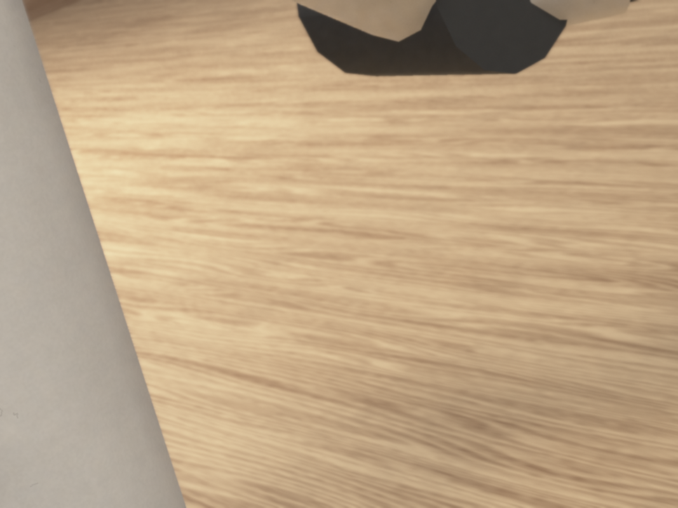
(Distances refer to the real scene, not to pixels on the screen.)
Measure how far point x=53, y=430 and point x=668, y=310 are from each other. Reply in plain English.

Taking depth into account, point x=53, y=430 and point x=668, y=310 are 25.4 inches apart.

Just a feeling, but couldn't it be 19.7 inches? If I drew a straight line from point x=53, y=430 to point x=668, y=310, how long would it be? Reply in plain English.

A string stretched from point x=53, y=430 to point x=668, y=310 would measure 25.4 inches.

